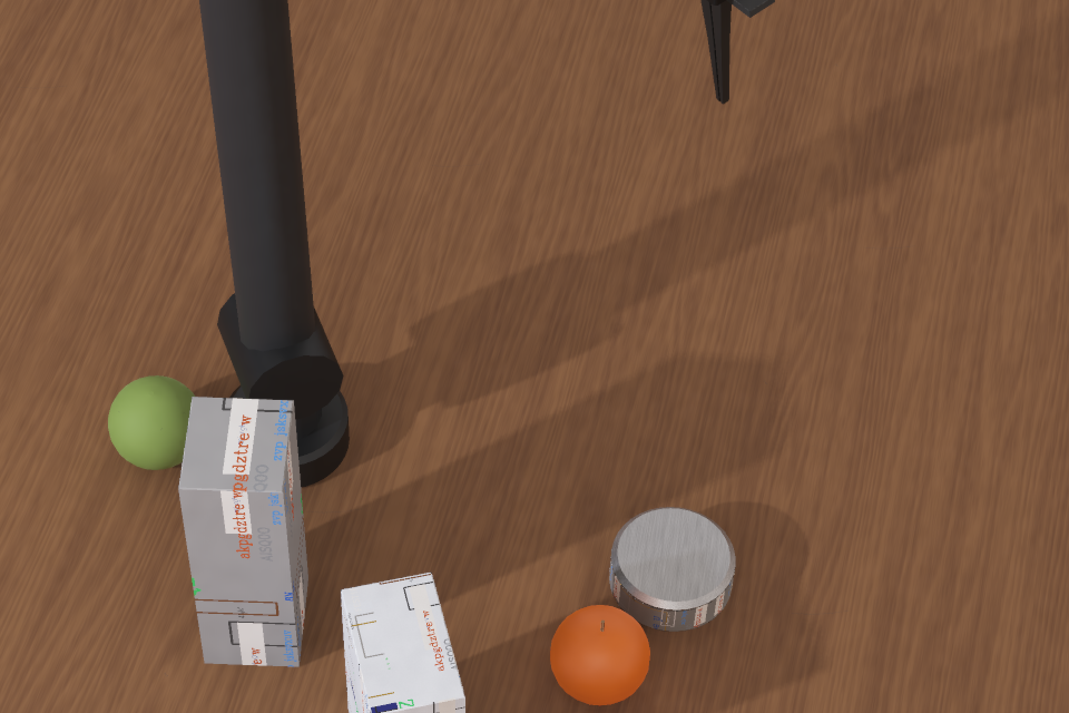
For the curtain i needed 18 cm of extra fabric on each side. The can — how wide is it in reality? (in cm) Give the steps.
Distance from the camera ≈ 164.1 cm
Edges: (610, 564), (733, 574)
Span in the image = sqrt((733 - 610)^2 + (574 - 564)^2) = 123 px
Focal length ≈ 2420 px
Physical span = distance from the camera * span in the image / focal length = 164.1 * 123 / 2420 = 8.3 cm
